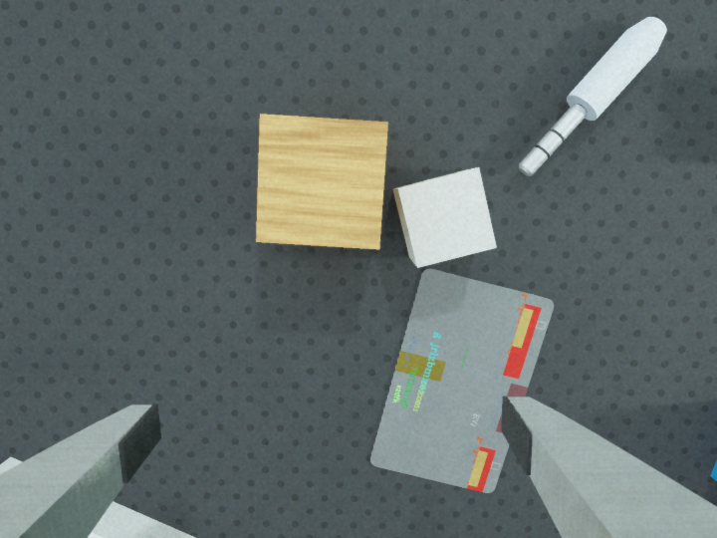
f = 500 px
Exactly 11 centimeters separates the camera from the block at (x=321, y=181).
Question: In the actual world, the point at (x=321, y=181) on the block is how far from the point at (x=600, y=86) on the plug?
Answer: 7.6 centimeters

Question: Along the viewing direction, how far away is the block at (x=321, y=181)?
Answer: 11 centimeters

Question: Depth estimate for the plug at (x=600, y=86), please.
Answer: 12.4 centimeters

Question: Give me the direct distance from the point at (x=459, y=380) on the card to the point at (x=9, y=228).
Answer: 13.6 centimeters

